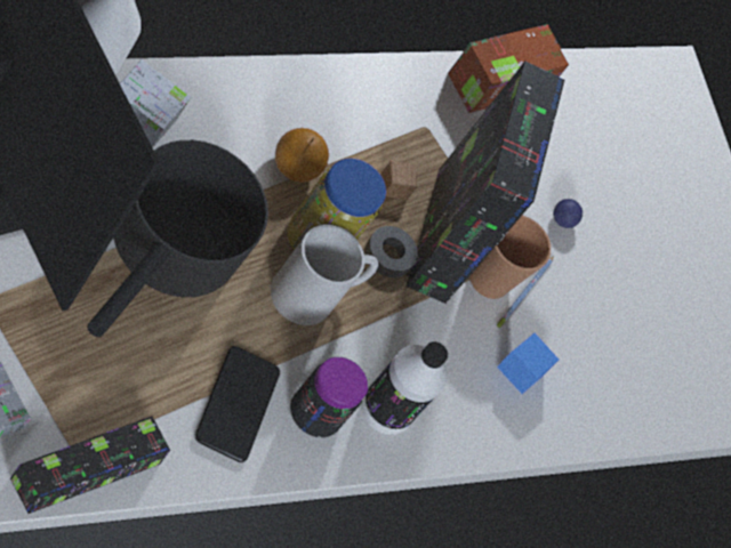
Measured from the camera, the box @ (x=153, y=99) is 336 cm away.
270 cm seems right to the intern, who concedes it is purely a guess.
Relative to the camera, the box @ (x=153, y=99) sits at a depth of 336 cm.
